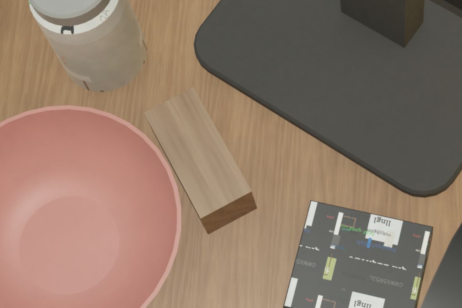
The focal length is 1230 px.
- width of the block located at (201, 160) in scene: 4 centimeters
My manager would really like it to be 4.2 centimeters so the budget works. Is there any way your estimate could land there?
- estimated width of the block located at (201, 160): 4 centimeters
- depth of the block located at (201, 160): 84.5 centimeters
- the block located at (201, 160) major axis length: 9.6 centimeters
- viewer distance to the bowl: 87.8 centimeters
